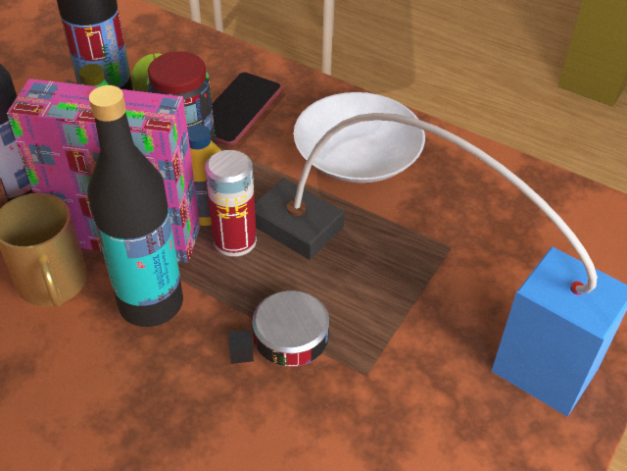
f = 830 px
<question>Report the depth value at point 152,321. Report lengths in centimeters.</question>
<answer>roughly 94 cm</answer>
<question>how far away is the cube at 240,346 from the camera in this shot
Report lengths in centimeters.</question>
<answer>roughly 90 cm</answer>
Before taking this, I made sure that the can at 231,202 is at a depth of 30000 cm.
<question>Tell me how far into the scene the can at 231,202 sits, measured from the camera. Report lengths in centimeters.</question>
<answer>30000 cm can't be right. It looks like about 94.3 cm.</answer>
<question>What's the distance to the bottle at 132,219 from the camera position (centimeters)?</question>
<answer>roughly 81.6 cm</answer>
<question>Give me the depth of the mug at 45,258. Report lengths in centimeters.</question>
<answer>roughly 89.8 cm</answer>
